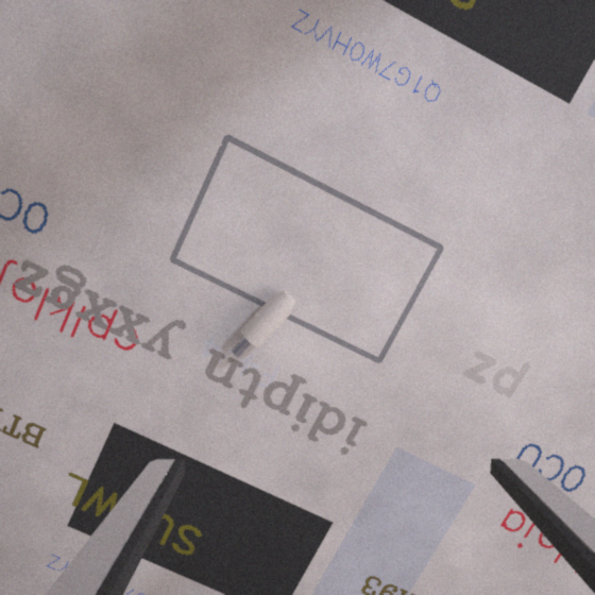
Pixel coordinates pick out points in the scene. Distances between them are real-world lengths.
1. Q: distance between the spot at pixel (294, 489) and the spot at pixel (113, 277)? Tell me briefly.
The distance is about 14.2 cm.
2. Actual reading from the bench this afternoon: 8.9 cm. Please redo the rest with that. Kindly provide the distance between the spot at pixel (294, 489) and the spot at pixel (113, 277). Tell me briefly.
From what you told me, 8.9 cm.
